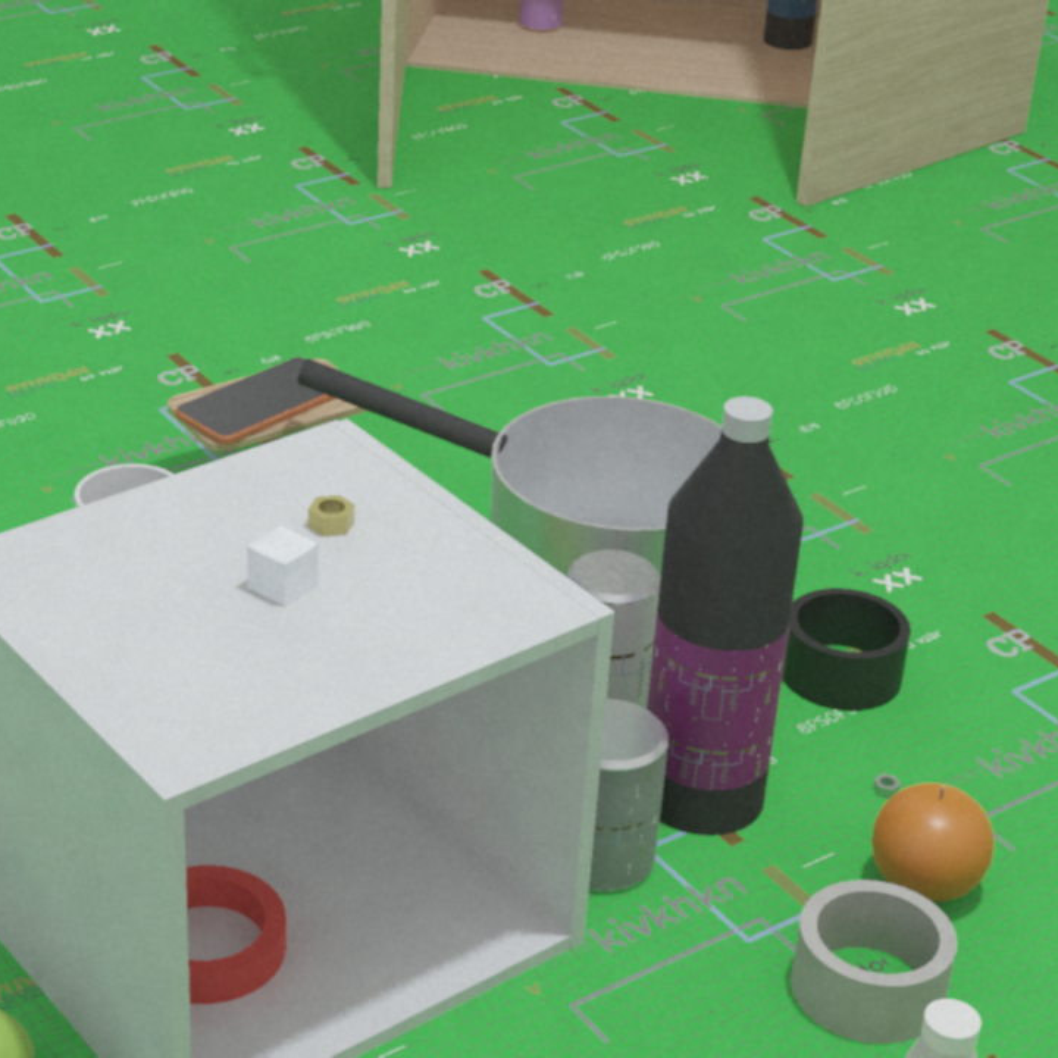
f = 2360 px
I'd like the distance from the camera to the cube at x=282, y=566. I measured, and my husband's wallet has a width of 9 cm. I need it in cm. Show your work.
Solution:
Actual size: about 4.1 cm
Edge pixels: (247, 565), (318, 565)
Size in pixels = 318 - 247 = 71 px
Distance from the camera = focal length * actual size / size in pixels = 2360 * 4.1 / 71 = 136.3 cm
